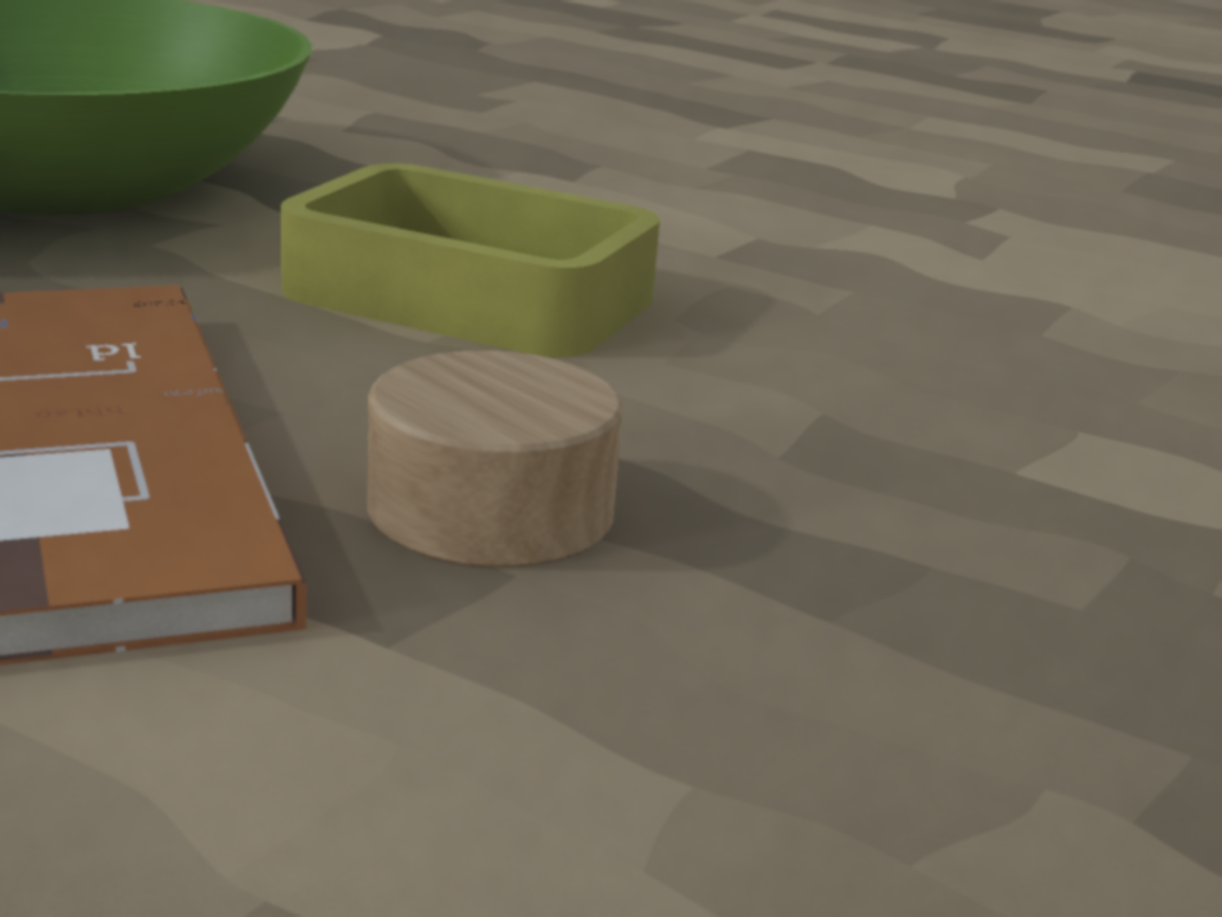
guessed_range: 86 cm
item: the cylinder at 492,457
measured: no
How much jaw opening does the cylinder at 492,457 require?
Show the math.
Distance from the camera ~ 37.5 cm
Edge pixels: (369, 450), (616, 467)
Apparent span = sqrt((616 - 369)**2 + (467 - 450)**2) = 248 px
Focal length ~ 1690 px
Real span = distance from the camera * apparent span / focal length = 37.5 * 248 / 1690 = 5.5 cm
